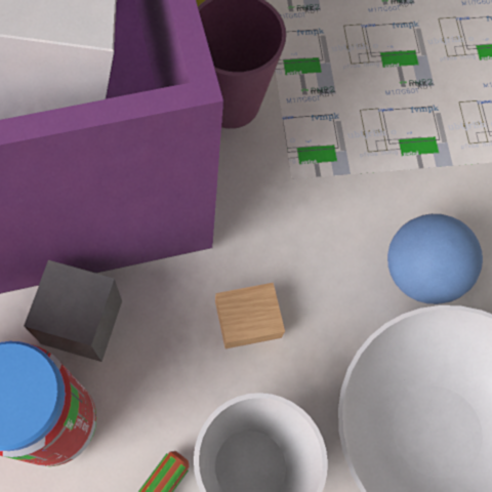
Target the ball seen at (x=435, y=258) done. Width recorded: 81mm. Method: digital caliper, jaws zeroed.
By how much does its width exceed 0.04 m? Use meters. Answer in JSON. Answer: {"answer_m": 0.041}
